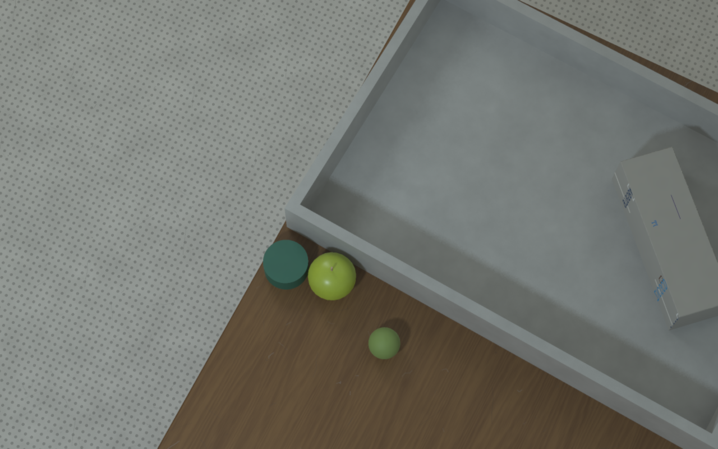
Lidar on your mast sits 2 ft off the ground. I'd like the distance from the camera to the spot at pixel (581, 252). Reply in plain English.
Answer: Relative to the camera, the spot at pixel (581, 252) sits at a depth of 6.4 ft.
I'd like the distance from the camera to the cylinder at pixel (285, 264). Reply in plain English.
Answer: Along the camera's viewing axis, the cylinder at pixel (285, 264) is 6.2 ft out.
